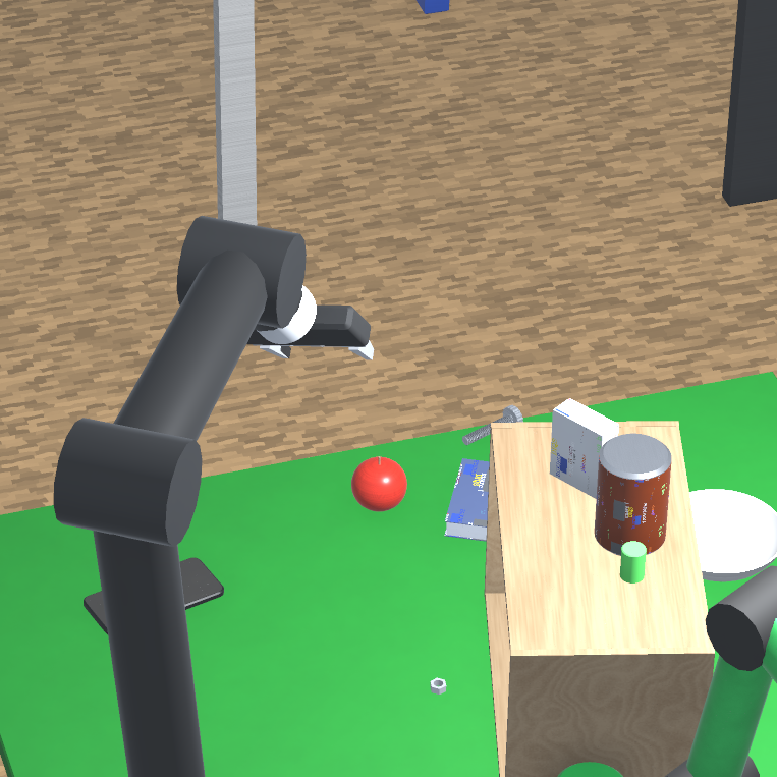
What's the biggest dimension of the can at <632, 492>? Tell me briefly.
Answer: The overall length of the can at <632, 492> works out to 0.11 meters.
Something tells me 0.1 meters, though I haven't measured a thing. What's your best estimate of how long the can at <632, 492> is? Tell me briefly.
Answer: The longest visible dimension of the can at <632, 492> is 0.11 meters.
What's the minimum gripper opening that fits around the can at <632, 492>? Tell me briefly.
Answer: The can at <632, 492> measures 0.07 meters across.
